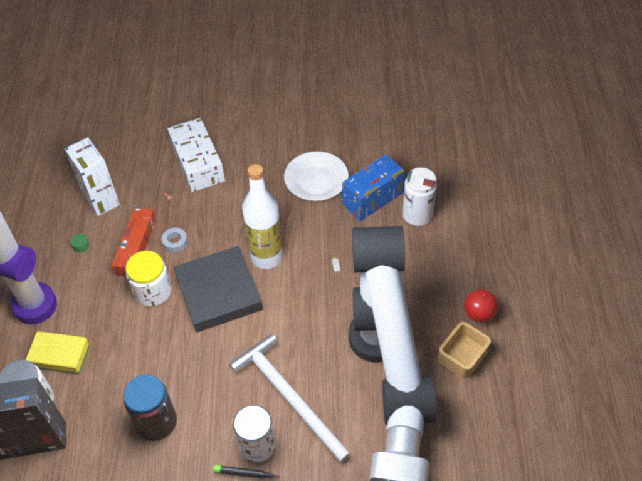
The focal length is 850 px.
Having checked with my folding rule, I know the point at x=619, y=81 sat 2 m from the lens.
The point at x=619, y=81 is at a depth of 2 m.
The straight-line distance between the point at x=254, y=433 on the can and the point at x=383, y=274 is 0.3 m.
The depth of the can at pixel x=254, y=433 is 1.4 m.
